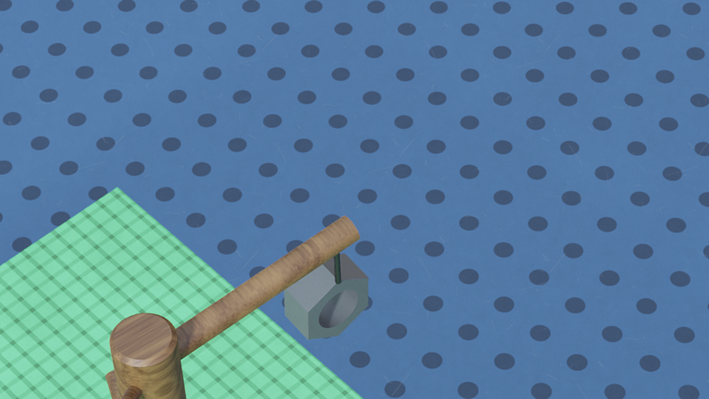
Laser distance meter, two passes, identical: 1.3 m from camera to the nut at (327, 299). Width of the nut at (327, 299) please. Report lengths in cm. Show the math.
Depth ≈ 130.0 cm (from the question)
Edge pixels: (296, 327), (359, 268)
Apparent size = sqrt((359 - 296)^2 + (327 - 268)^2) = 86 px
Focal length ≈ 2200 px
Real size = depth * apparent size / focal length = 130.0 * 86 / 2200 = 5.1 cm
